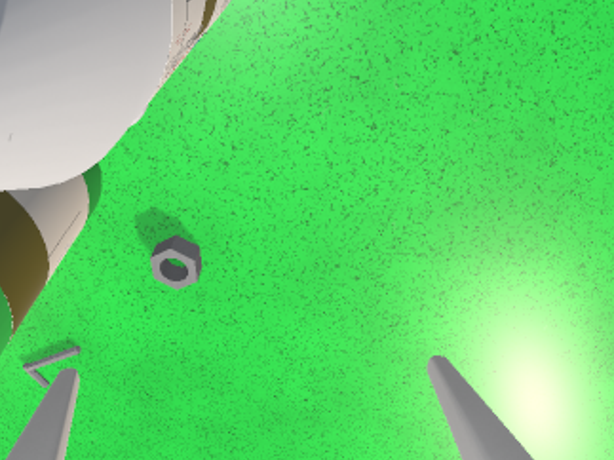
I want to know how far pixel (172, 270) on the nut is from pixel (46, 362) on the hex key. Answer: 11.3 centimetres.
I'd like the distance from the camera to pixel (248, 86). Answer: 18.8 centimetres.
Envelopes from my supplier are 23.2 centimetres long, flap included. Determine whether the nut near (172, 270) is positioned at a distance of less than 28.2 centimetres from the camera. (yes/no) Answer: Yes.
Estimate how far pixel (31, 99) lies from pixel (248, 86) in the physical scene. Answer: 13.2 centimetres.
